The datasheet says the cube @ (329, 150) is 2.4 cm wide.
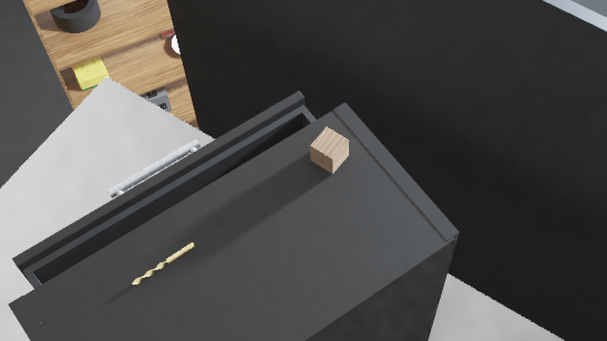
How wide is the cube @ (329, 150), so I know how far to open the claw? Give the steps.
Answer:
Physical size ≈ 2.4 cm (given)
So the width is 2.4 cm.
